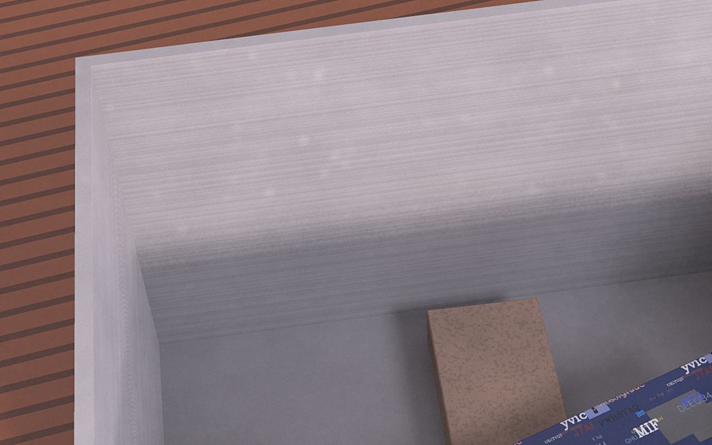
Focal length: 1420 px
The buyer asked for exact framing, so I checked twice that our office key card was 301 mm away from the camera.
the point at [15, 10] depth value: 1058 mm
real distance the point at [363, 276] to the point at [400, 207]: 59 mm
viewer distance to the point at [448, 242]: 800 mm
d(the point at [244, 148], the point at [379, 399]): 171 mm
